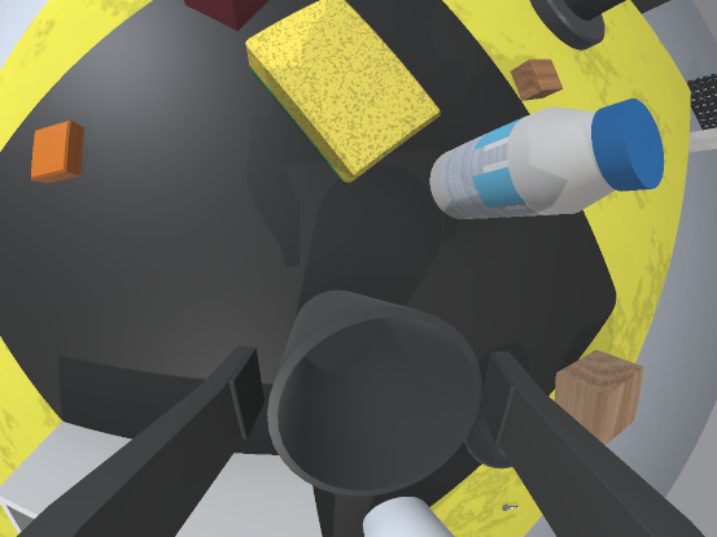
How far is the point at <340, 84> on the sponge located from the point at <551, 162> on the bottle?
4 in
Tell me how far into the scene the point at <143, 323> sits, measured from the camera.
6 in
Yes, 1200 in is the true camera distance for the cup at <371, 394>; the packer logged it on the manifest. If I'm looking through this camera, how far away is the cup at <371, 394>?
Roughly 6 in. The 1200 in figure must have the wrong number or unit.
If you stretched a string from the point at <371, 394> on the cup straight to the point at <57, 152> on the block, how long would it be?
9 in
